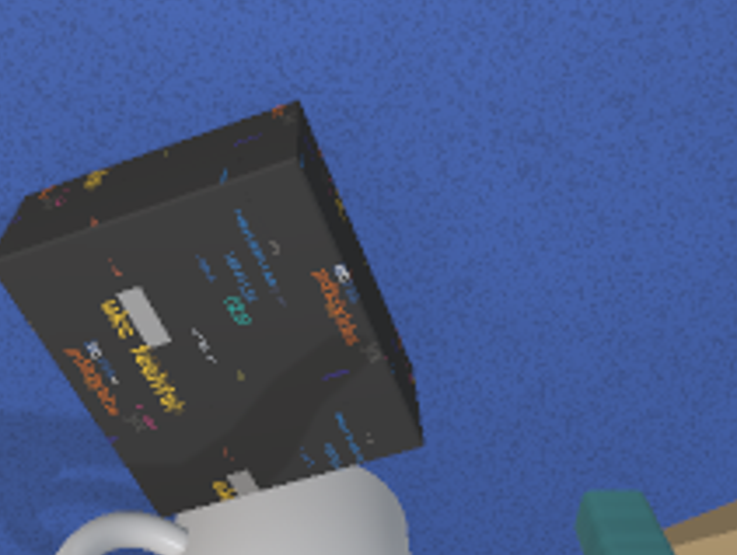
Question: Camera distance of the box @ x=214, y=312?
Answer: 205 millimetres

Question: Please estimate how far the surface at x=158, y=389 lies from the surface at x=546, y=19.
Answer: 131 millimetres

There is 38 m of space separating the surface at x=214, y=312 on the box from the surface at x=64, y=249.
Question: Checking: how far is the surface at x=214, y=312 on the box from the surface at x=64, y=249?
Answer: I think there's been a mix-up: it looks like 38 millimetres, not 38 m.

